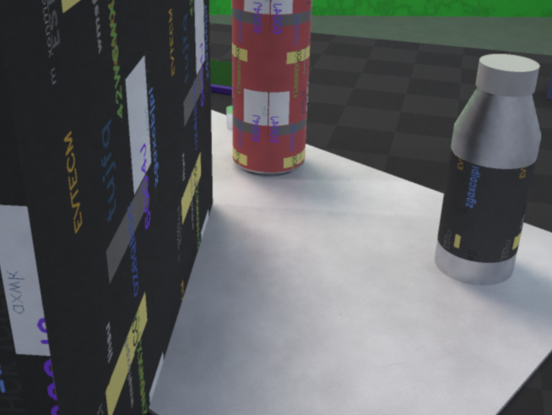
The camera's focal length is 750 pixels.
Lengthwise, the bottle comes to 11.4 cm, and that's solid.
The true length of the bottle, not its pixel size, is 11.4 cm.
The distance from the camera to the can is 44.5 cm.
